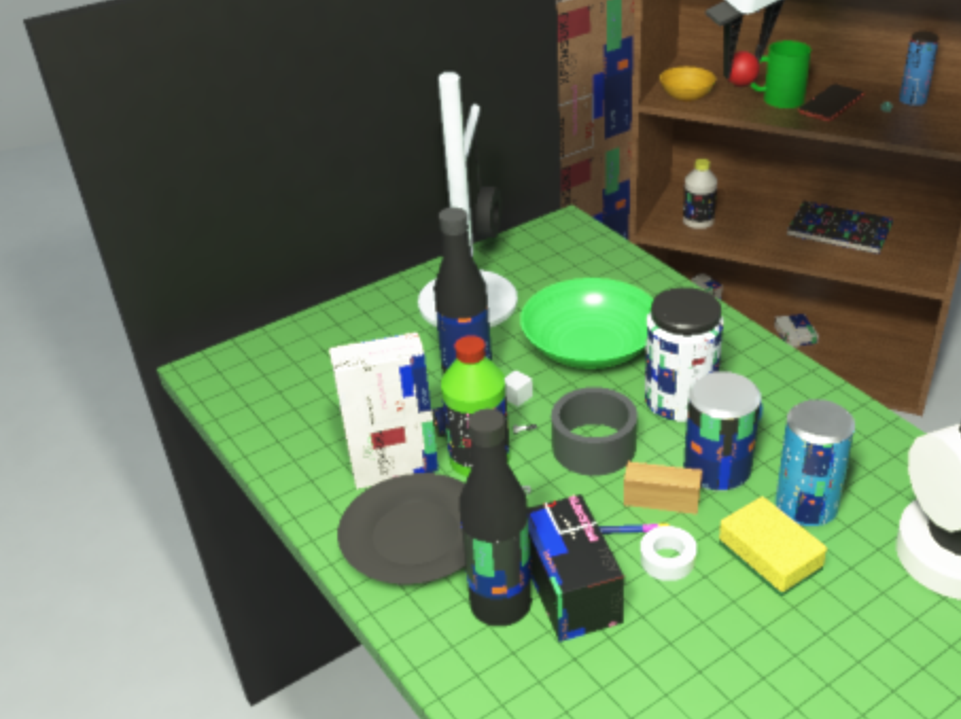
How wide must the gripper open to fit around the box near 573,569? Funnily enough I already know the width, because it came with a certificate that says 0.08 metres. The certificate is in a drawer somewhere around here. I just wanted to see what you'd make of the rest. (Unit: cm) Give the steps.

Physical span ≈ 8.0 cm (your figure)
No estimate is needed, so the answer is 8.0 cm.
